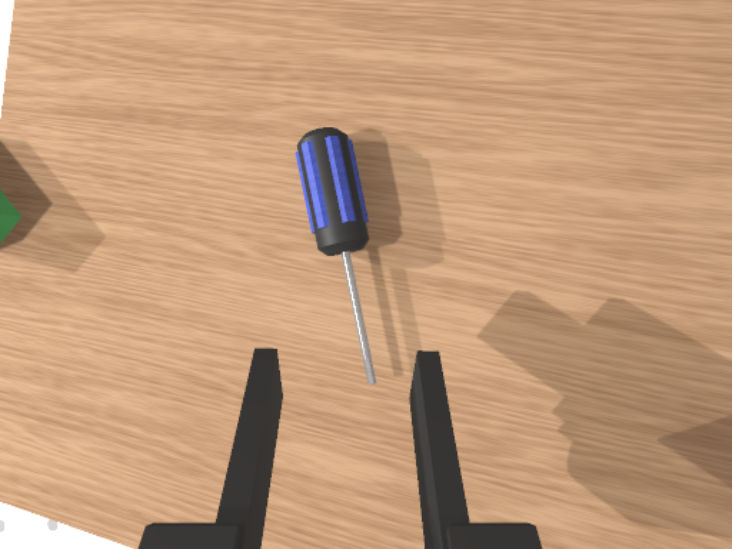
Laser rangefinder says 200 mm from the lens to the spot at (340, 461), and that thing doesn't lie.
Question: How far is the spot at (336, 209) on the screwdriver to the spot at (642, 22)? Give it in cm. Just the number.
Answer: 13.4

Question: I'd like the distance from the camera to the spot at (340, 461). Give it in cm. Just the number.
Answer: 20

